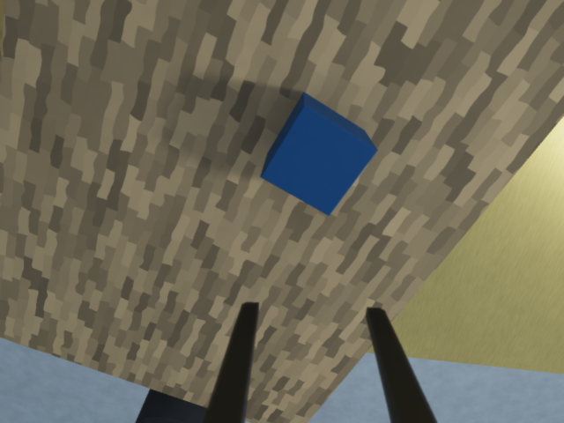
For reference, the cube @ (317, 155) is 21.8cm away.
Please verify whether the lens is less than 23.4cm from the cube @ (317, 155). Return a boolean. True
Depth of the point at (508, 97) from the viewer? That's 24.7cm.
